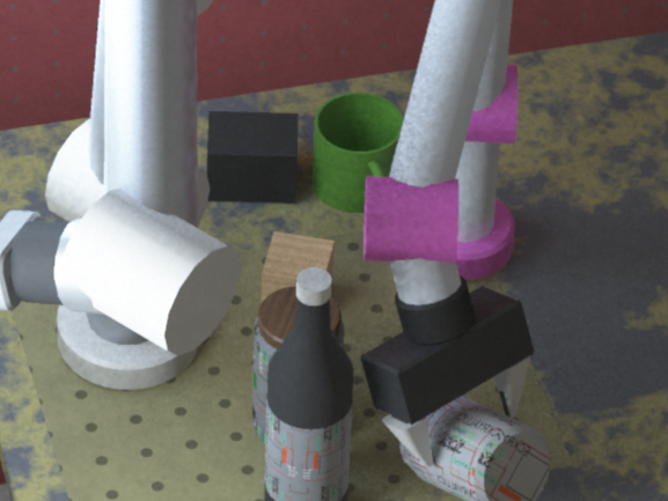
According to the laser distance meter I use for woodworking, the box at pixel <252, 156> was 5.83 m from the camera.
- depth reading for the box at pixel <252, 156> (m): 5.83
